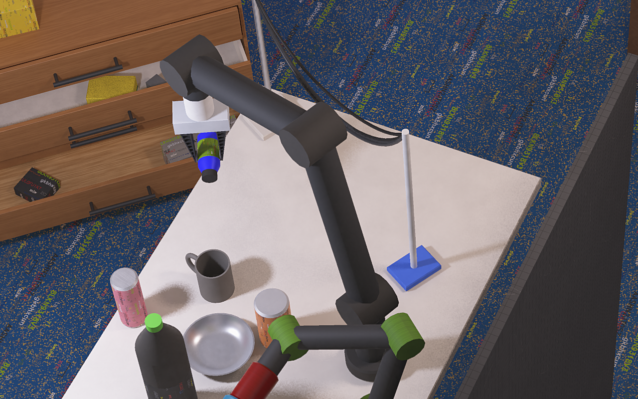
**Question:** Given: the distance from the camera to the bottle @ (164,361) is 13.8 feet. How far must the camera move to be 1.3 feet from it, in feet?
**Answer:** 12.5 feet

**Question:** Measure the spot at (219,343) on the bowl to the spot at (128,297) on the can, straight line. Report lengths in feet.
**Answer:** 0.7 feet

